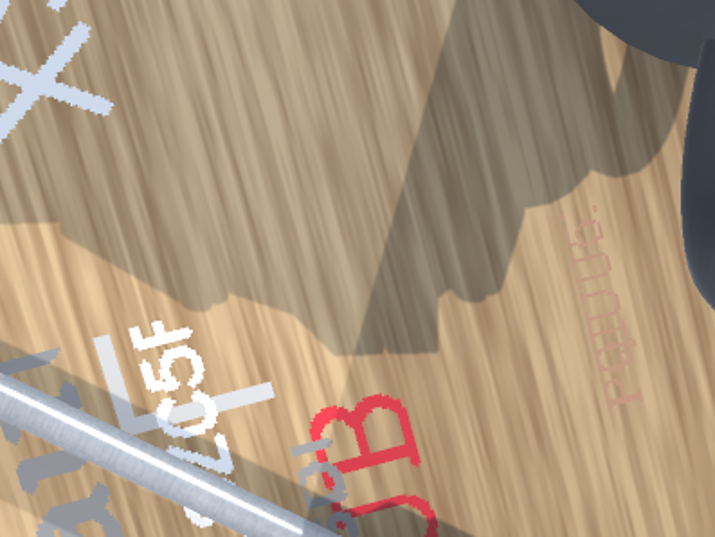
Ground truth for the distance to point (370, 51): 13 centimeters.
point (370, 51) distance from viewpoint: 13 centimeters
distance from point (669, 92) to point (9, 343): 9 centimeters
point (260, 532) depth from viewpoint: 13 centimeters
